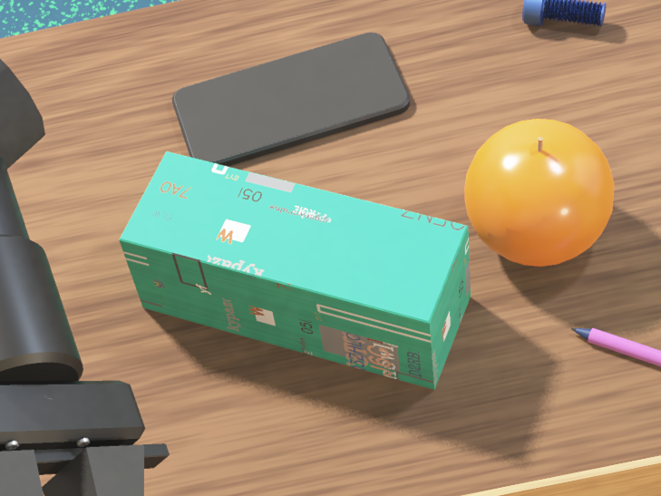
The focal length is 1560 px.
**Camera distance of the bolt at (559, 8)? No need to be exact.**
It's about 99 cm away.

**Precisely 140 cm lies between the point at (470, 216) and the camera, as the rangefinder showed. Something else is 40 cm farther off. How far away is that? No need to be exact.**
Going by the figure you gave, it's 180 cm.

